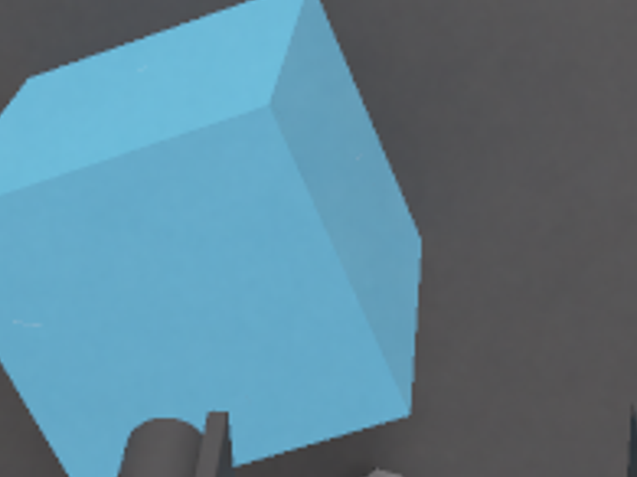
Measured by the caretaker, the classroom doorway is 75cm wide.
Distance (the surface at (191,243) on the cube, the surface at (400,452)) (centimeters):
7
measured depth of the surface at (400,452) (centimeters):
21
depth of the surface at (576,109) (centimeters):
18
